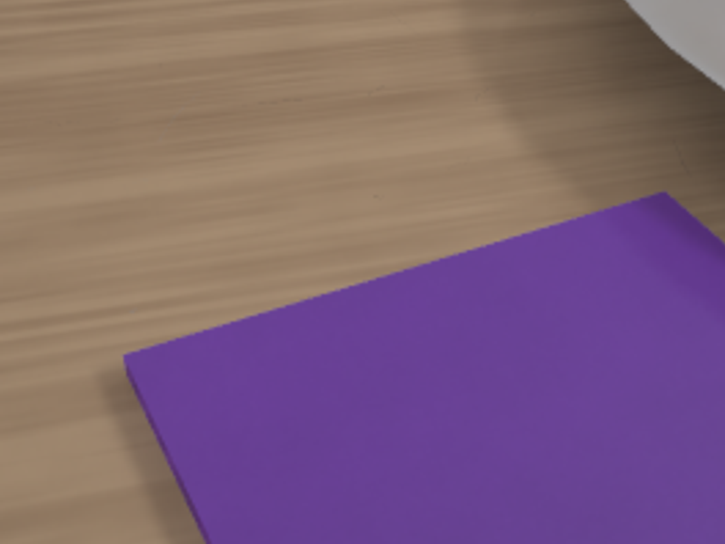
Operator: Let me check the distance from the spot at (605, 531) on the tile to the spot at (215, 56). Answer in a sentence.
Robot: The distance from the spot at (605, 531) on the tile to the spot at (215, 56) is 14 cm.
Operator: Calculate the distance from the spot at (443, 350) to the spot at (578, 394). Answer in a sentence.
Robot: From the spot at (443, 350) to the spot at (578, 394) it is 2 cm.
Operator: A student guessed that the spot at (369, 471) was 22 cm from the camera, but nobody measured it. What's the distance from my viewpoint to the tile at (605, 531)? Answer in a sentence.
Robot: The range from the camera to the tile at (605, 531) is 14 cm.
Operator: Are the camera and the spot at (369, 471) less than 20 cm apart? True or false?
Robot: true
